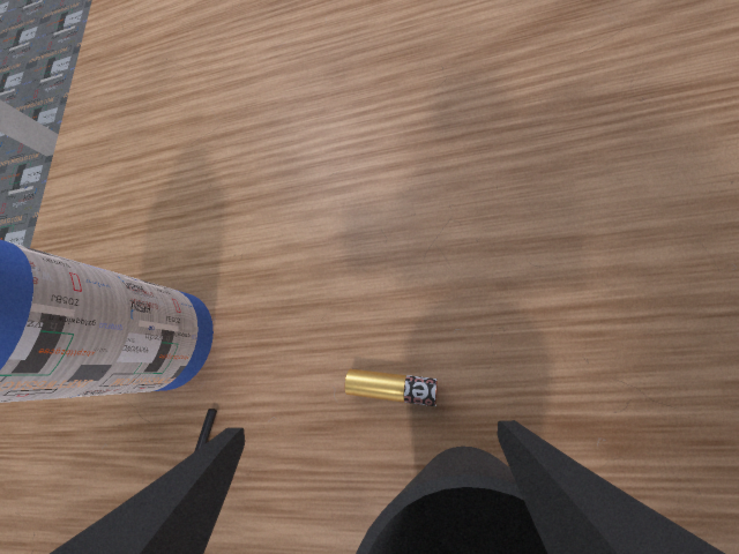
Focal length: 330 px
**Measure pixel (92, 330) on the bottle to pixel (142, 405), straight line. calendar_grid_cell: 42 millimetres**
~103 millimetres

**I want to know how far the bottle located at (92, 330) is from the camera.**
~152 millimetres

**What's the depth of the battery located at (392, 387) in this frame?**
~178 millimetres

